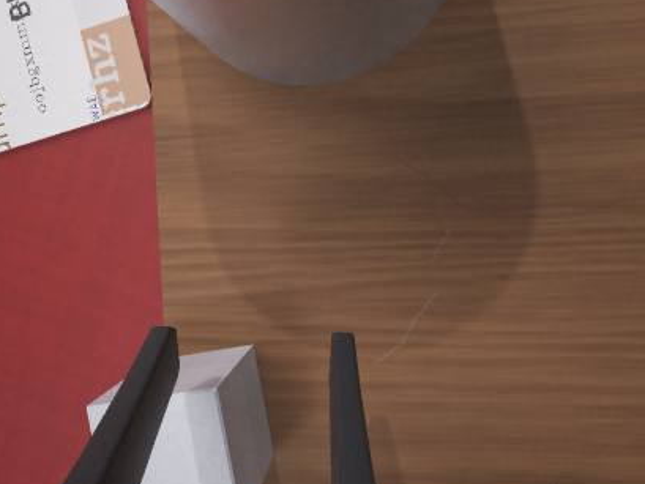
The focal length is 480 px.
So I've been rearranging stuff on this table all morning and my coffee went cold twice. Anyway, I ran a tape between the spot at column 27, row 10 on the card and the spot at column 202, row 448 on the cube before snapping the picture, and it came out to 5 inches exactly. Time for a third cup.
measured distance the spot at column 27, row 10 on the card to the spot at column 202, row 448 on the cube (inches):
5
